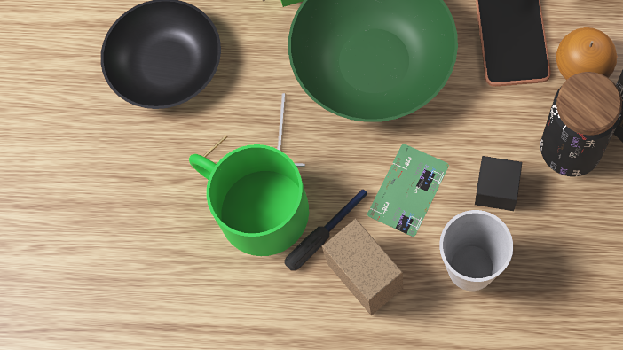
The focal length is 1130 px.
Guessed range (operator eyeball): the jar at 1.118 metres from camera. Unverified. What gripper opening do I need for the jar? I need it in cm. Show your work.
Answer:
Distance from the camera ≈ 105.3 cm
Opposite edges: (550, 114), (611, 134)
Size in the image = √((611 − 550)² + (134 − 114)²) = 64 px
Real size = distance from the camera × size in the image ÷ focal length = 105.3 × 64 ÷ 1130 = 6.0 cm
